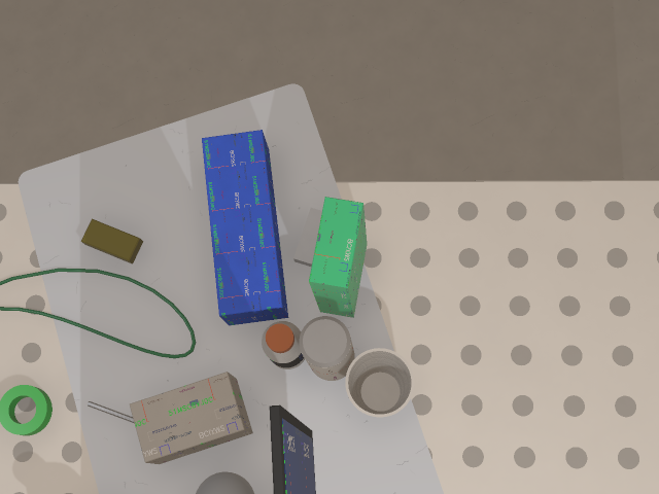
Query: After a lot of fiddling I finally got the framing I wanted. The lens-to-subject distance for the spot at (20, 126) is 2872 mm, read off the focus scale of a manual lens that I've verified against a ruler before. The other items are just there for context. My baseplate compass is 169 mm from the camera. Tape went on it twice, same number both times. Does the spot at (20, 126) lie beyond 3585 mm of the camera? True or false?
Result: False
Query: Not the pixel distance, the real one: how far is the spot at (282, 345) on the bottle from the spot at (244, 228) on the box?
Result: 188 mm
